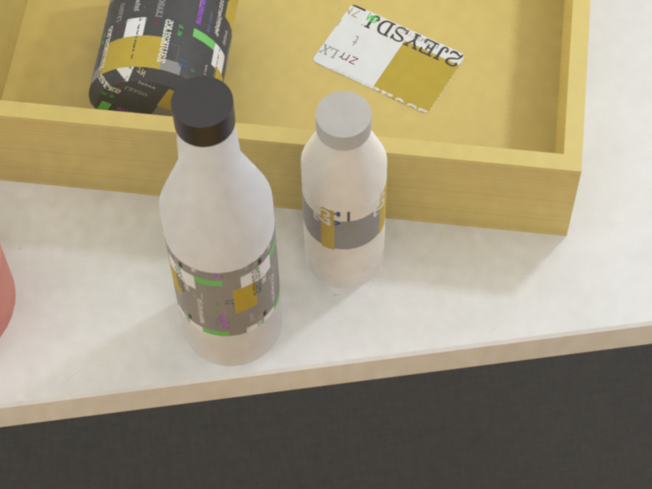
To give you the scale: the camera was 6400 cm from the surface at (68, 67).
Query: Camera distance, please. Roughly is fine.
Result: I think there's been a mix-up: it looks like 107 cm, not 6400 cm.
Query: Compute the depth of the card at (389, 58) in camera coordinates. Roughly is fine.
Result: 107 cm
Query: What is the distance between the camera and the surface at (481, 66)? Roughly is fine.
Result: 107 cm
